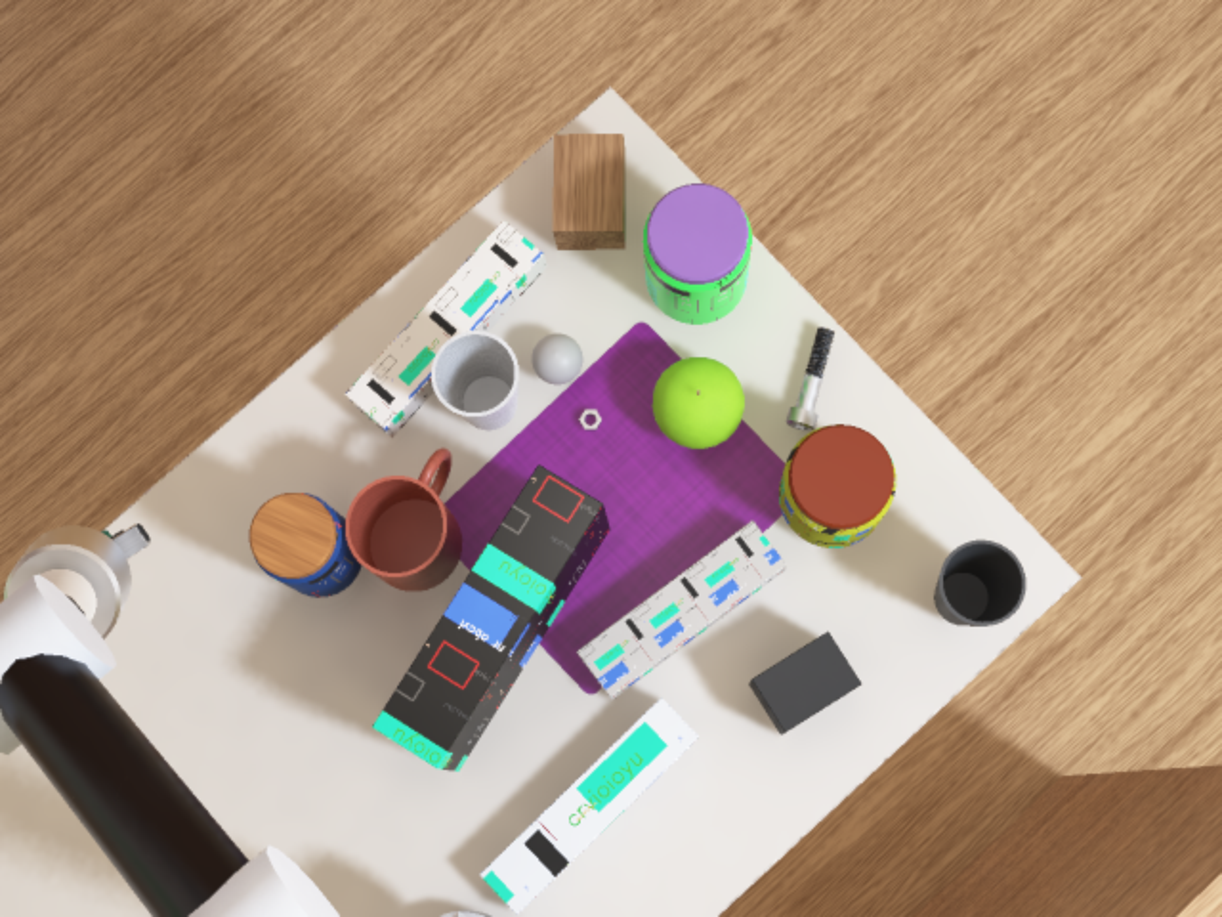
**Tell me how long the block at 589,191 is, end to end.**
0.09 m

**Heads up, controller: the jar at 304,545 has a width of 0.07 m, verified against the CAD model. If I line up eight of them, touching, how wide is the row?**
0.56 m

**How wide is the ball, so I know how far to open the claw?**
0.04 m

